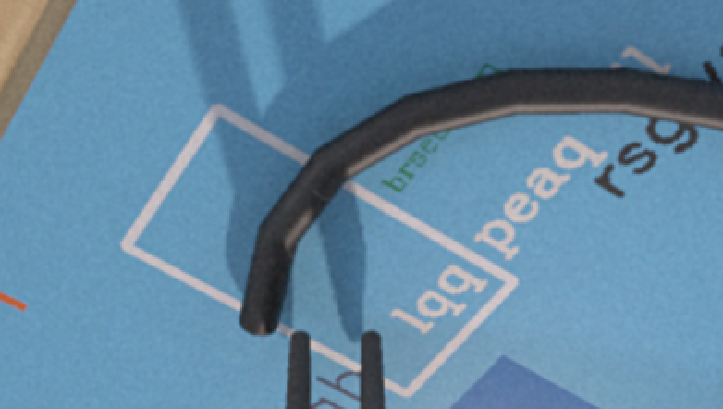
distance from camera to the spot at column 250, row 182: 14.5 centimeters
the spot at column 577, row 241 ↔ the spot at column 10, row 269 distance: 9.2 centimeters
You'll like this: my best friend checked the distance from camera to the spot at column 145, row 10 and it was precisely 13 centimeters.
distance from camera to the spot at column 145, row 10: 13 centimeters
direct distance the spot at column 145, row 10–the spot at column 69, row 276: 5 centimeters
